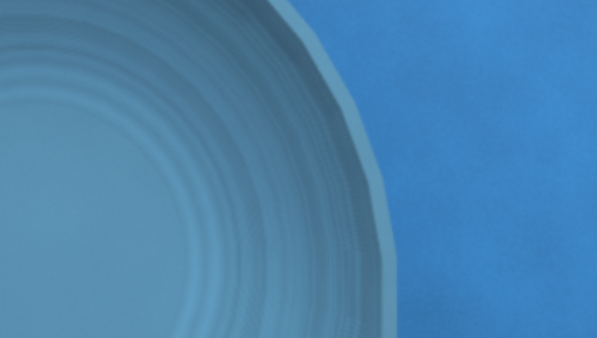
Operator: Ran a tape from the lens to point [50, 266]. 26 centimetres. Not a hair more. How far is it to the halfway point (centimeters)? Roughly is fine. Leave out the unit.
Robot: 13
